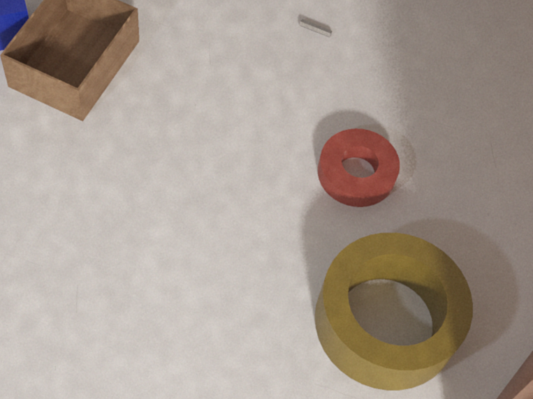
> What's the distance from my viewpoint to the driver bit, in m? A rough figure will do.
0.91
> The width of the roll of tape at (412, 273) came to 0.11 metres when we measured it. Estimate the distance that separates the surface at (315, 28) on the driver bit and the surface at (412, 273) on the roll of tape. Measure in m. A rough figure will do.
0.27
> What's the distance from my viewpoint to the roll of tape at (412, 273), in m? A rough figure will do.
0.75
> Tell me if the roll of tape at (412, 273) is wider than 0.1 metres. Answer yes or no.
yes
